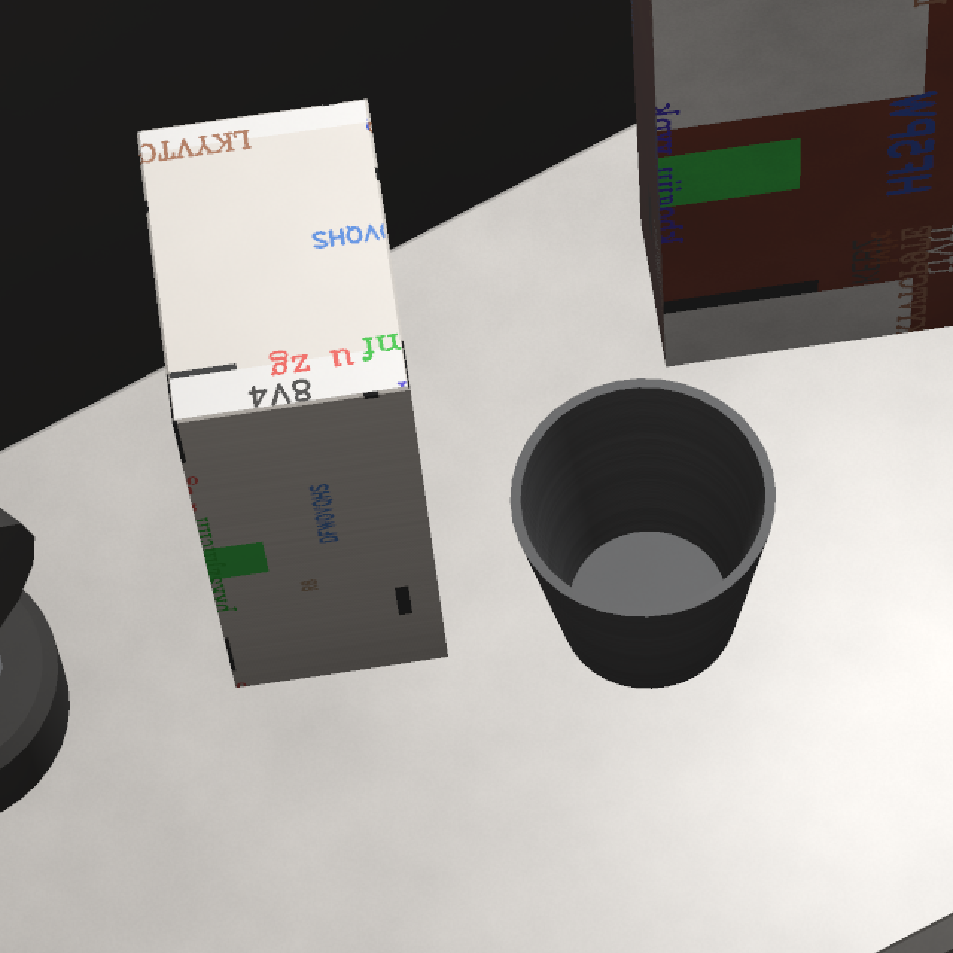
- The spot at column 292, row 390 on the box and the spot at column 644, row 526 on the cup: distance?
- 0.2 meters
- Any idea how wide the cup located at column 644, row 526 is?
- 0.08 meters
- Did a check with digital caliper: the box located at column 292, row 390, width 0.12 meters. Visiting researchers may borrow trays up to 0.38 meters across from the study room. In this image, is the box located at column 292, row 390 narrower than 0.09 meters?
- nope
